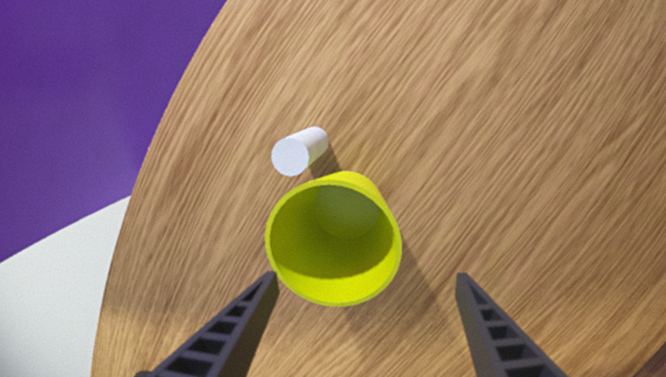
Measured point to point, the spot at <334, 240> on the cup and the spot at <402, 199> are 2.5 inches apart.
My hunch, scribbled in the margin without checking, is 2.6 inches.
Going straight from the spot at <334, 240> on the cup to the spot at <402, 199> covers 2.5 inches.
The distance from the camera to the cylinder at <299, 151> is 8.1 inches.
